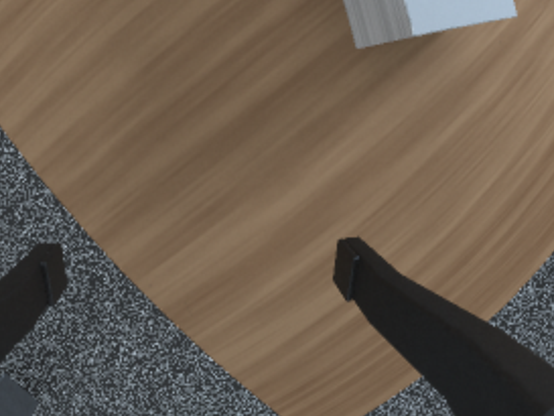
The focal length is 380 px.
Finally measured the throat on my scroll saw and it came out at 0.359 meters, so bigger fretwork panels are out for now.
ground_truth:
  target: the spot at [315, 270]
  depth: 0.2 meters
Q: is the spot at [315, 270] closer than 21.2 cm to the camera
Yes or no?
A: Yes.
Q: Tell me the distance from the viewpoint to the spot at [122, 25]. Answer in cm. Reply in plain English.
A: 14.5 cm.
